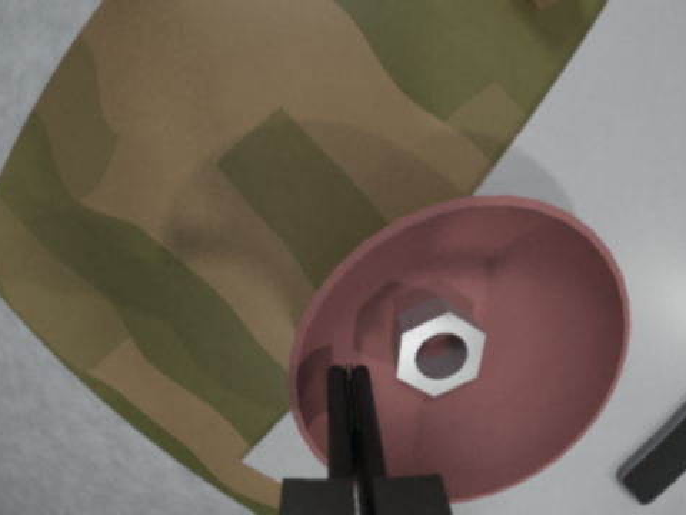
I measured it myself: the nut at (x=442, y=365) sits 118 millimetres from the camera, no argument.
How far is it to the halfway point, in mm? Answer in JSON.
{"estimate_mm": 59}
